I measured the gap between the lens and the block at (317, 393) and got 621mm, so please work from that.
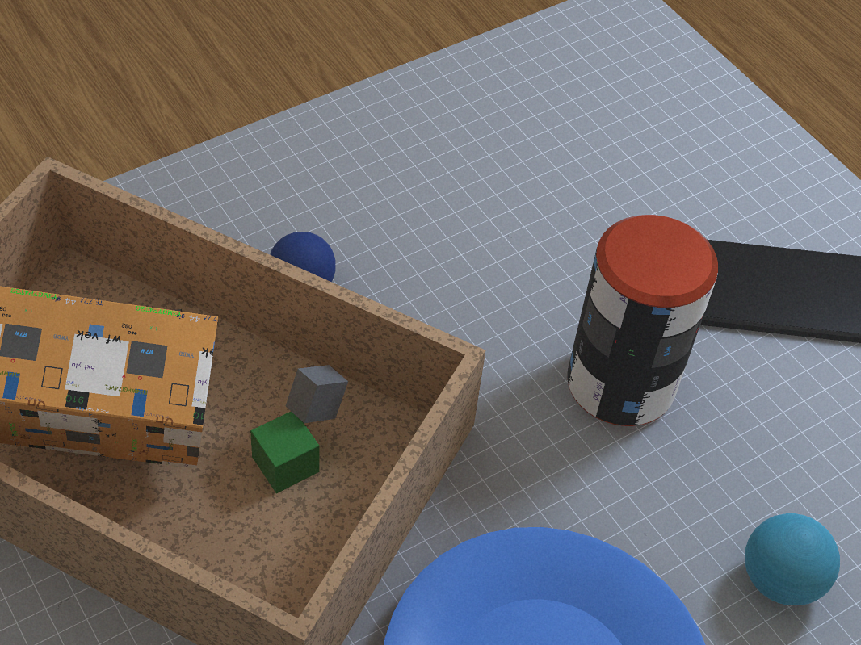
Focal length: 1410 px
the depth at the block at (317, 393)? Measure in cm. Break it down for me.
Depth: about 62.1 cm (your figure)
Answer: 62.1 cm
